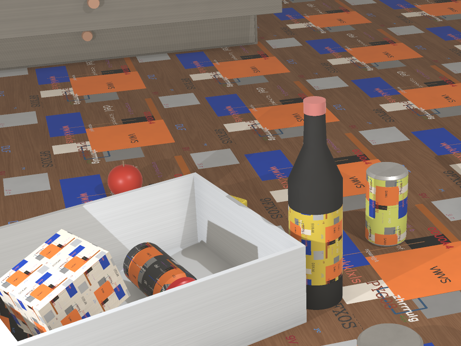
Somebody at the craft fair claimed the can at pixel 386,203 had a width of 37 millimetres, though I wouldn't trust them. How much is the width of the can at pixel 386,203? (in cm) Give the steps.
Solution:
Depth ≈ 150.8 cm
Opposite edges: (365, 204), (406, 204)
Size in pixels = 406 - 365 = 41 px
Focal length ≈ 960 px
True size = depth × size in pixels / focal length = 150.8 × 41 / 960 = 6.4 cm
